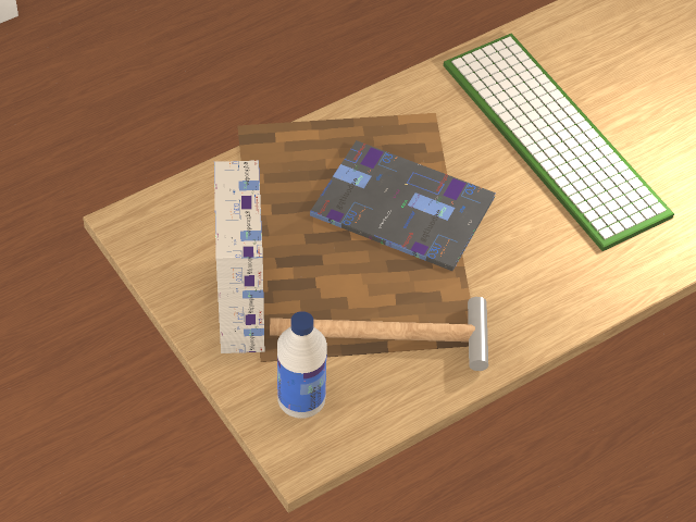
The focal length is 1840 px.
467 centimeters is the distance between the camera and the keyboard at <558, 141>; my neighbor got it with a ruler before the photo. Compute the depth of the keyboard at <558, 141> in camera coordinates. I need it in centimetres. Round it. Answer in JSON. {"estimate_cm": 467}
